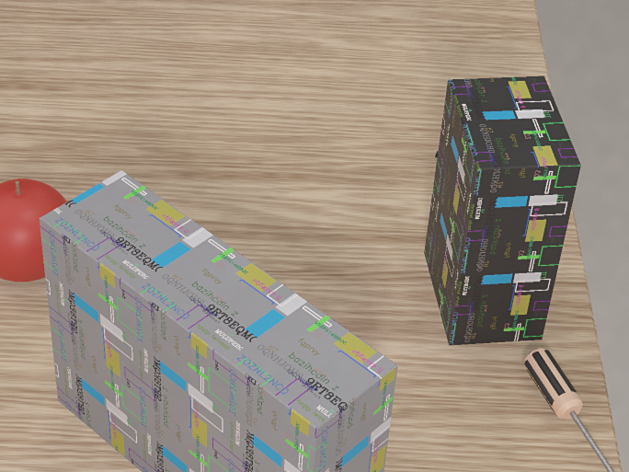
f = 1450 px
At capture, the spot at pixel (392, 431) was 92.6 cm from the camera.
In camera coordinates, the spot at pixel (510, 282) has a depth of 94.8 cm.
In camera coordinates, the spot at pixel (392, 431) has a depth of 92.6 cm.
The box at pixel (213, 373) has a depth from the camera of 76.7 cm.
